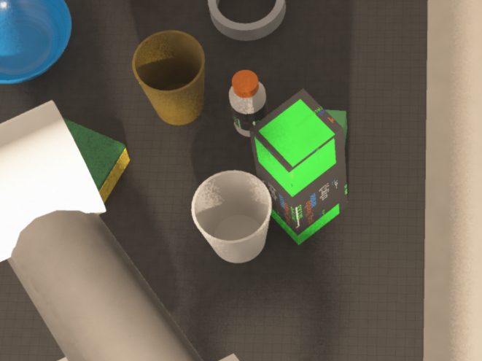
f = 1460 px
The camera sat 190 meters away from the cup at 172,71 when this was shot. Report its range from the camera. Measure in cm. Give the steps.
190 meters can't be right, so I'll go by the picture.
Actual size: about 8.2 cm
Opposite edges: (136, 77), (203, 77)
Size in the image = 203 - 136 = 67 px
Depth = focal length * actual size / size in the image = 1460 * 8.2 / 67 = 178.7 cm
